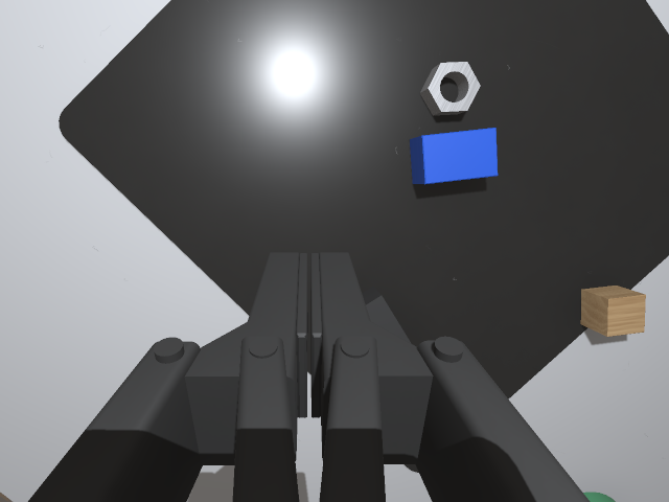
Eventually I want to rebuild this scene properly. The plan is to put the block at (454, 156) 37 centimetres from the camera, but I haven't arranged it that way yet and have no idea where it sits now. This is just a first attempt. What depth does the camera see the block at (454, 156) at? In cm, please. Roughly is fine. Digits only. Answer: 35
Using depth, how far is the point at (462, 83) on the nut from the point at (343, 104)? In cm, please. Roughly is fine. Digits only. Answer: 10
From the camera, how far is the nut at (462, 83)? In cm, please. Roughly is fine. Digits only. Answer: 37
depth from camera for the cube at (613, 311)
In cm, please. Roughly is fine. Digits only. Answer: 39
